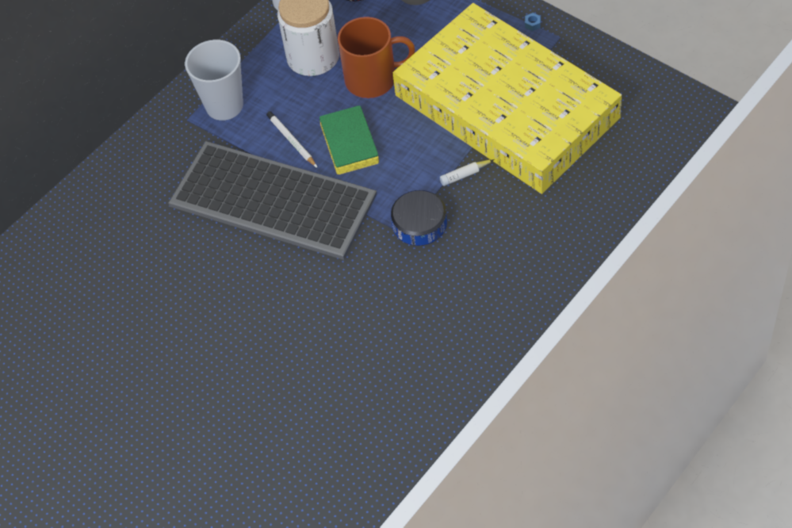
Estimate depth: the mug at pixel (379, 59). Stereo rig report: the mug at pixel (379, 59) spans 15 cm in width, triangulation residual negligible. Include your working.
Actual span ≈ 15.0 cm (as stated)
Edges: (337, 38), (392, 74)
Span in pixels = √((392 - 337)² + (74 - 38)²) = 66 px
Focal length ≈ 1520 px
Distance from the camera = focal length × actual span / span in pixels = 1520 × 15.0 / 66 = 345.5 cm
